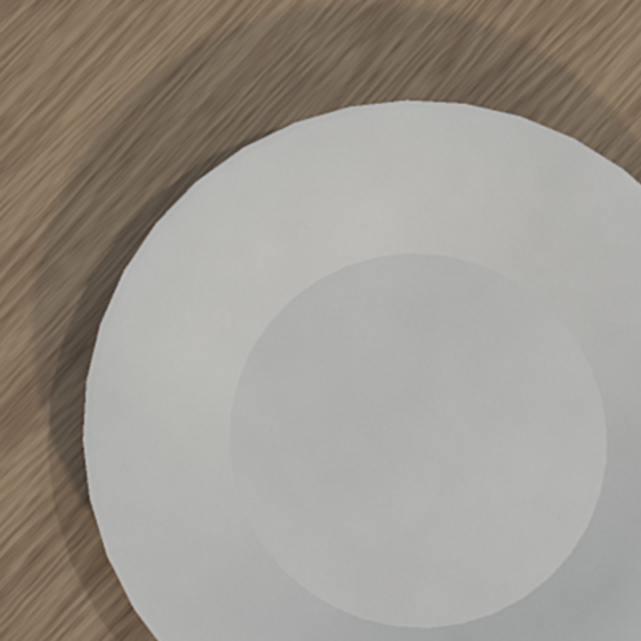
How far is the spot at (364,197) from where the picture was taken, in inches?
Approximately 33.3 in.
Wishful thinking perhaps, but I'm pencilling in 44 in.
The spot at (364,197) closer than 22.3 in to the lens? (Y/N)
N
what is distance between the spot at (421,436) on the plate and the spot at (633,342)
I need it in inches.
Roughly 2.8 in in a straight line.
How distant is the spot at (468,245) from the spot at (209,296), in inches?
Approximately 3.2 in.
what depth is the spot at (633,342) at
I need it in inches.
The spot at (633,342) sits about 33.1 in away.
